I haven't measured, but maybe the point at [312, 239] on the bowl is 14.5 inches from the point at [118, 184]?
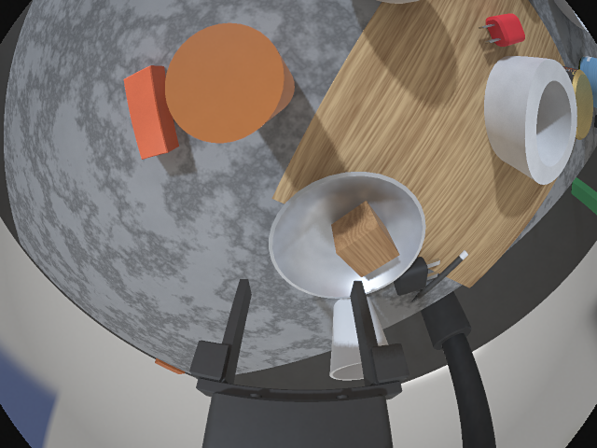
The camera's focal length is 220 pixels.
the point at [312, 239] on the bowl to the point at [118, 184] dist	8 inches
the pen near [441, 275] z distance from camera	8.6 inches
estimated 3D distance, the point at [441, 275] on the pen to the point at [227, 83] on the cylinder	10.9 inches
